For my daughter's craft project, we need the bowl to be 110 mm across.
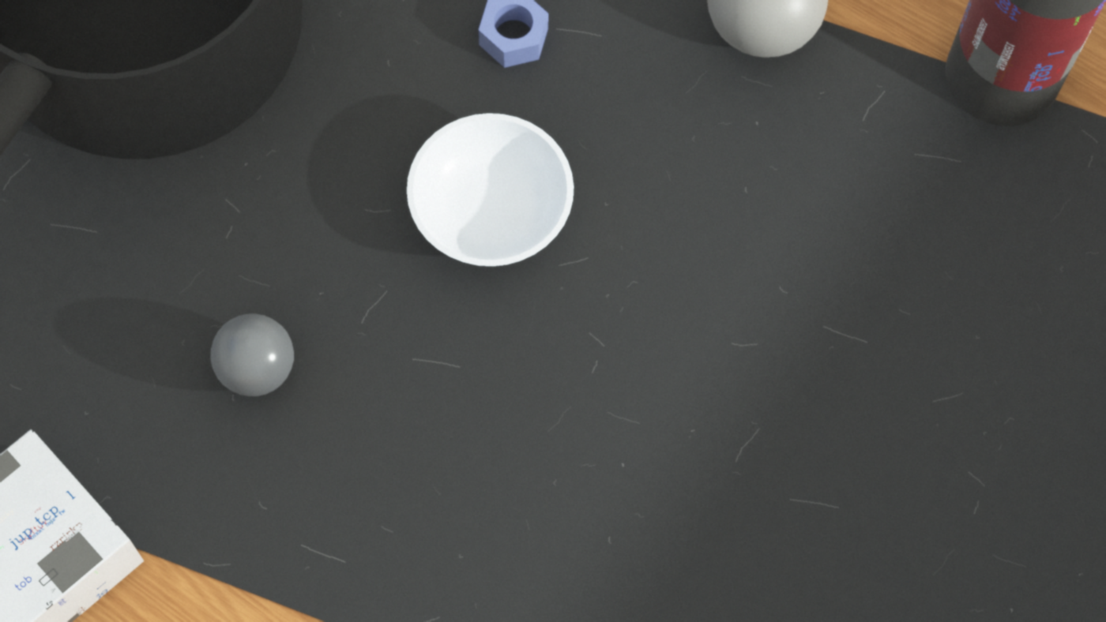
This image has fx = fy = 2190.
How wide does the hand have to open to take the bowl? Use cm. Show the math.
Depth ≈ 108.4 cm
Opposite edges: (407, 189), (573, 189)
Apparent size = 573 − 407 = 166 px
Physical size = depth × apparent size ÷ focal length = 108.4 × 166 ÷ 2190 = 8.2 cm
